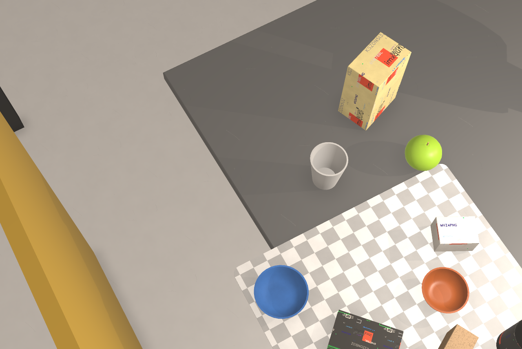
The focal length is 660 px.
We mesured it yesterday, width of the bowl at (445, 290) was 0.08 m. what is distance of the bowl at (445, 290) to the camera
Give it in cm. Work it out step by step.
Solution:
Actual size ≈ 8.0 cm (from the question)
Endpoints: (422, 290), (468, 290)
Size in pixels = 468 − 422 = 46 px
Depth = focal length × actual size ÷ size in pixels = 660 × 8.0 ÷ 46 = 114.8 cm
